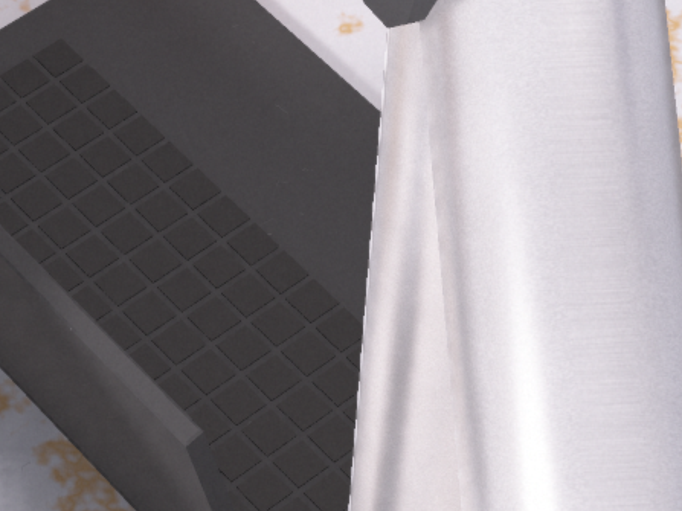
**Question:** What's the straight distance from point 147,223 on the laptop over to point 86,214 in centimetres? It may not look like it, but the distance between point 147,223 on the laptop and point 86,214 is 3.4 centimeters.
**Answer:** 3.4 centimeters

